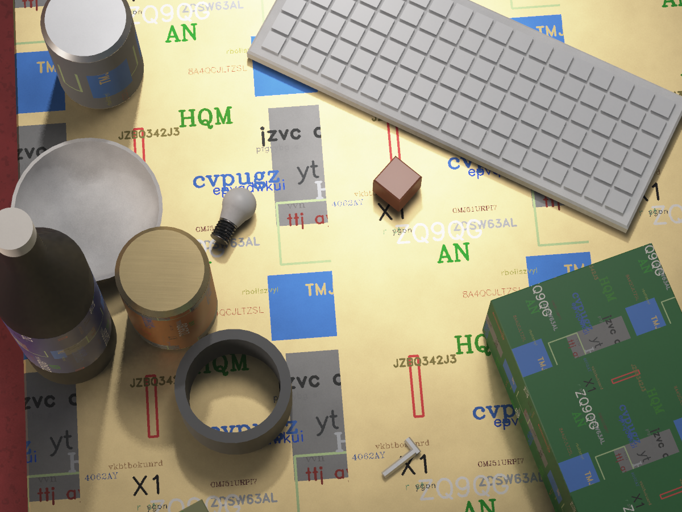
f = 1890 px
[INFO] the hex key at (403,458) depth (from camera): 1.53 m
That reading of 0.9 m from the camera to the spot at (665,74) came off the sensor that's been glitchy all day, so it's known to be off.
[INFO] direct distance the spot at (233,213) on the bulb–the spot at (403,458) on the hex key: 0.25 m
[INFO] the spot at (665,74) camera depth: 1.63 m
